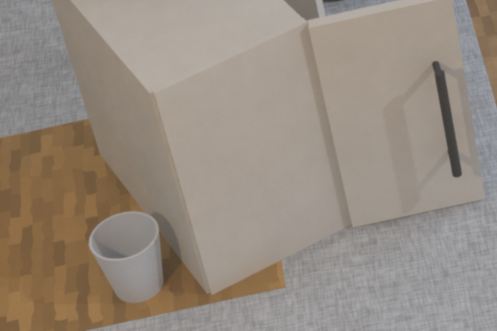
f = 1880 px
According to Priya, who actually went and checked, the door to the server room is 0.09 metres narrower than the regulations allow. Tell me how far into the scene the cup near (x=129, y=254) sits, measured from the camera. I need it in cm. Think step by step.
Physical size ≈ 7.0 cm
Opposite edges: (103, 271), (159, 243)
Size in pixels = sqrt((159 - 103)^2 + (271 - 243)^2) = 63 px
Distance = focal length * physical size / size in pixels = 1880 * 7.0 / 63 = 208.9 cm
